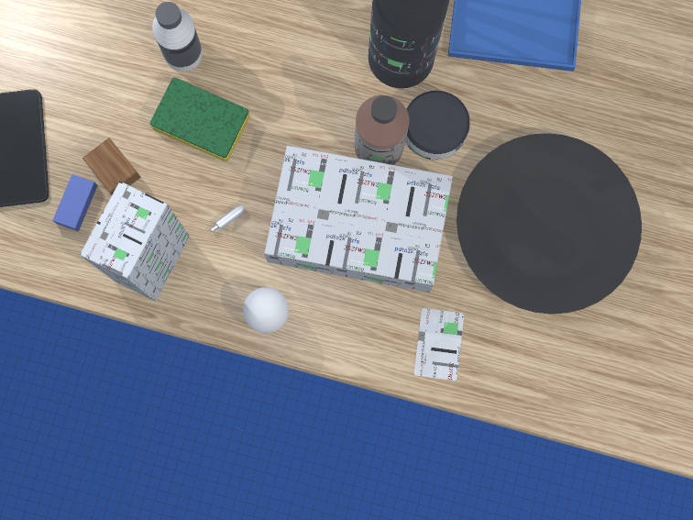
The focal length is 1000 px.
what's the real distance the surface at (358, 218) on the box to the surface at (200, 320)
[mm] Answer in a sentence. Measured in 3D, the distance from the surface at (358, 218) on the box to the surface at (200, 320) is 239 mm.
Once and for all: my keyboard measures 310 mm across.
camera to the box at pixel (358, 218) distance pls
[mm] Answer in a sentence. The box at pixel (358, 218) has a depth from the camera of 1233 mm.
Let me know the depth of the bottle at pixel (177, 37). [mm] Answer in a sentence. Relative to the camera, the bottle at pixel (177, 37) sits at a depth of 1234 mm.
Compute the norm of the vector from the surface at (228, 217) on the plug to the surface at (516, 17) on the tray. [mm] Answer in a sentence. The segment joining the surface at (228, 217) on the plug and the surface at (516, 17) on the tray has a length of 468 mm.
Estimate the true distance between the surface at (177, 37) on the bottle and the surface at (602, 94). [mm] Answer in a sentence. In the real scene, the surface at (177, 37) on the bottle and the surface at (602, 94) are separated by 557 mm, point to point.
